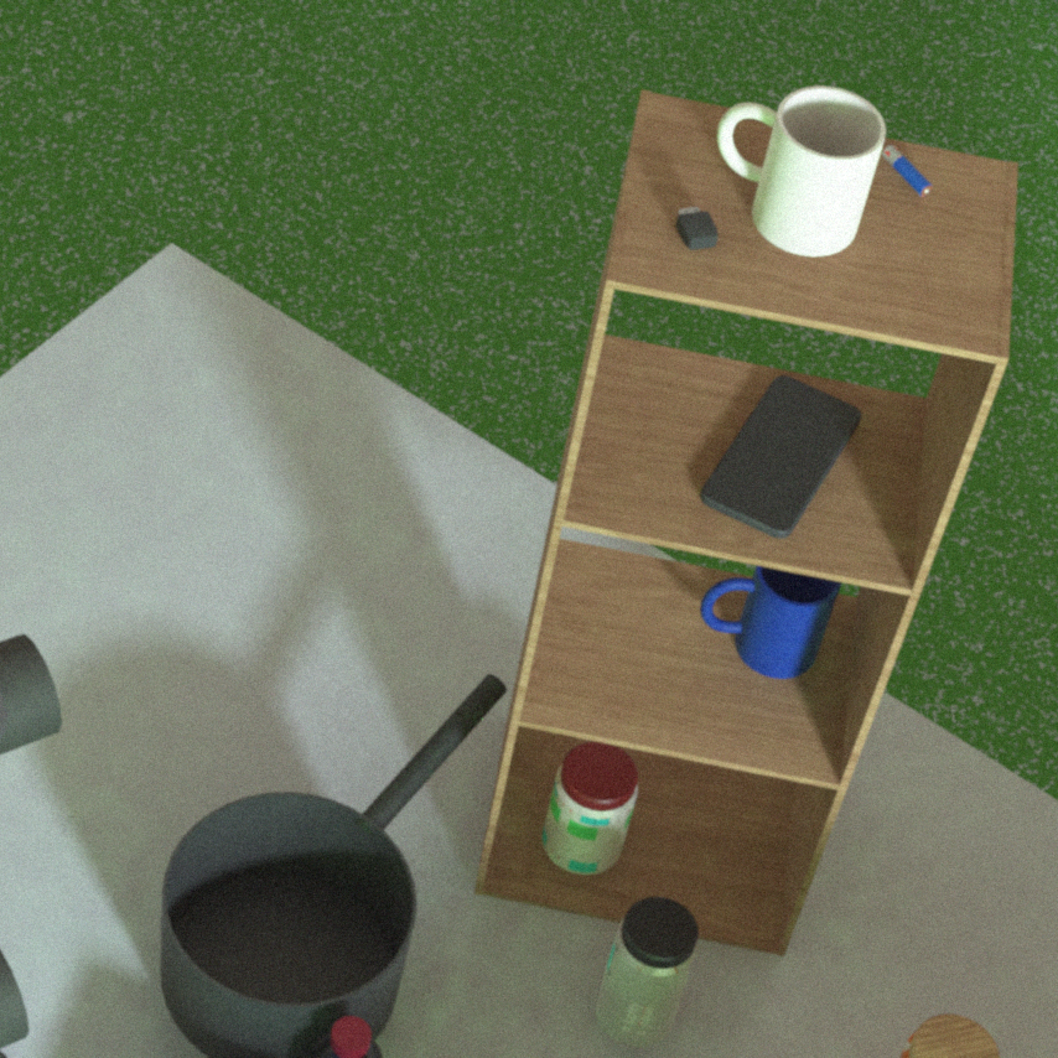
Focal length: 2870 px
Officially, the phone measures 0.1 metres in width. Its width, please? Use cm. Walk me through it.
Real span ≈ 10.0 cm (as stated)
No estimate is needed, so the answer is 10.0 cm.
